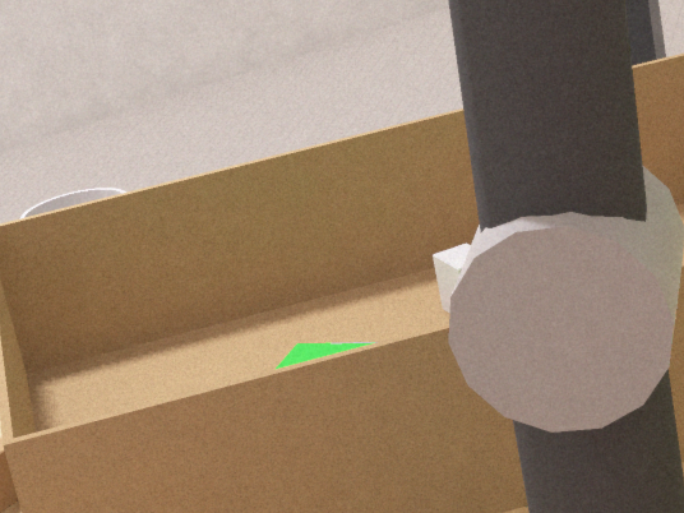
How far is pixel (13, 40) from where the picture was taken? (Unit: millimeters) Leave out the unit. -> 4578
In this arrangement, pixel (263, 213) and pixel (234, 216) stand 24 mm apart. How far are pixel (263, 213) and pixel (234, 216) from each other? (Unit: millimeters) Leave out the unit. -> 24
